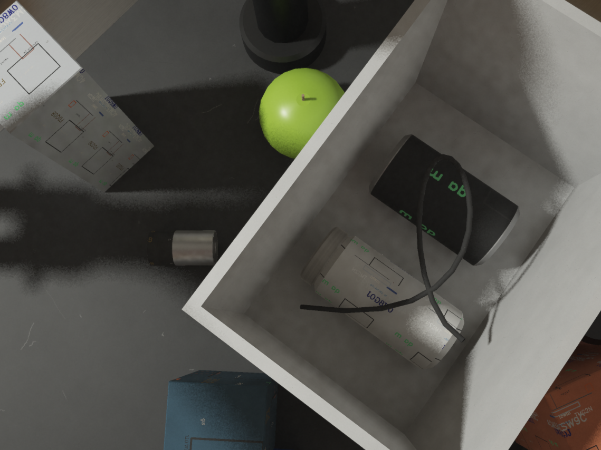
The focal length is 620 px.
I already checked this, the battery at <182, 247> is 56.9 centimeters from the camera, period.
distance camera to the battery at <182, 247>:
56.9 centimeters
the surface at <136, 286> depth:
59.8 centimeters
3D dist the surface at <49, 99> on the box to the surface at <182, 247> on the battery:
18.8 centimeters
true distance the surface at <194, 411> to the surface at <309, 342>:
15.4 centimeters
